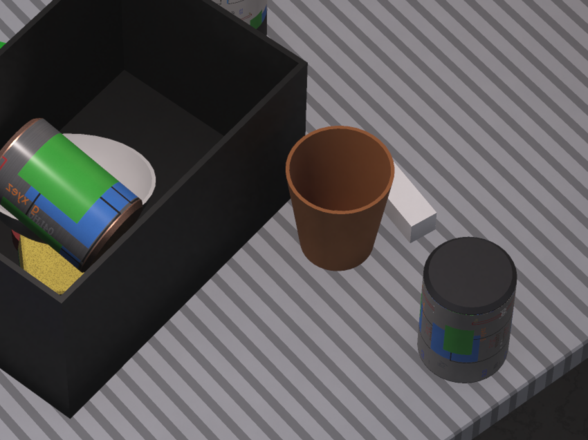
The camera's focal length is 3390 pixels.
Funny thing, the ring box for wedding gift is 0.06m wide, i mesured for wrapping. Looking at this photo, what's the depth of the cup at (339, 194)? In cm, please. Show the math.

Actual span ≈ 12.0 cm
Edge pixels: (312, 262), (352, 127)
Span in the image = √((352 − 312)² + (262 − 127)²) = 141 px
Distance from the camera = focal length × actual span / span in the image = 3390 × 12.0 / 141 = 288.5 cm
